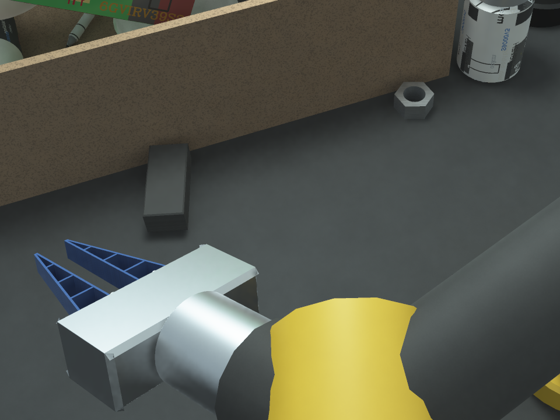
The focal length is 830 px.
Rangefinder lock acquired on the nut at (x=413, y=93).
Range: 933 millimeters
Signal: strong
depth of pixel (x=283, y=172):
886 millimeters
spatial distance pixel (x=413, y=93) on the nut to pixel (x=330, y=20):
152 millimeters
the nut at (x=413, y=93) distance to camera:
933 millimeters
